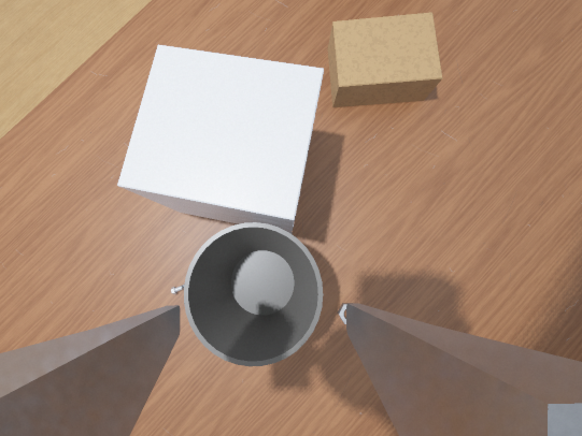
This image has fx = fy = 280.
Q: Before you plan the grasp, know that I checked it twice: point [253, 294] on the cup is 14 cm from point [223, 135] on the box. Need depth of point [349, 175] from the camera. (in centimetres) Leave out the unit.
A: 26
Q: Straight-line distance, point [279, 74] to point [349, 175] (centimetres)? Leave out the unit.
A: 12
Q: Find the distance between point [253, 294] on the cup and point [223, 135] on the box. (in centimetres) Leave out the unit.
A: 14
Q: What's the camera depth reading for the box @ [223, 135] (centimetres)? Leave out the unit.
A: 16
